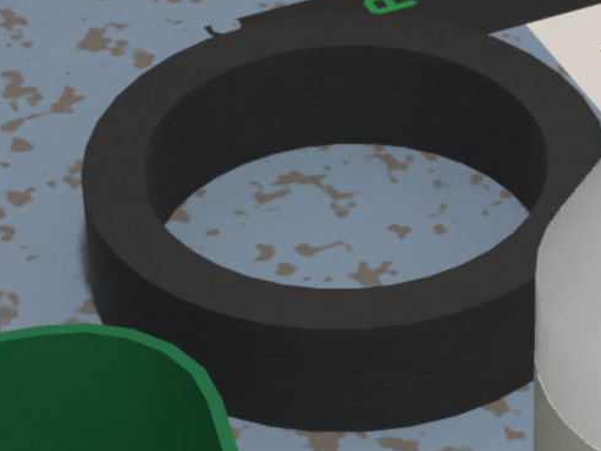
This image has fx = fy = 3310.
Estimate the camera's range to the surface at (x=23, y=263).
63.7 cm

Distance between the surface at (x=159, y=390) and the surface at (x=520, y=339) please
7 cm

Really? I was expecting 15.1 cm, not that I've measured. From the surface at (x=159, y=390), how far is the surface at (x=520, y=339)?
7 cm

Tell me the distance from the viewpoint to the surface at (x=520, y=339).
59.6 cm

